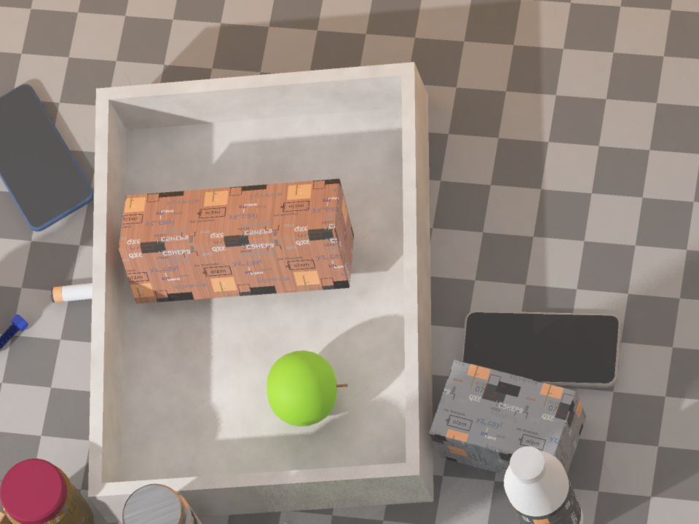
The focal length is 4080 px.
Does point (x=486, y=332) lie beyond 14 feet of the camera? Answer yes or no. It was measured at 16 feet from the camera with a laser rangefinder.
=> Yes
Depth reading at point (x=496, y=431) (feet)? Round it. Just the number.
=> 16
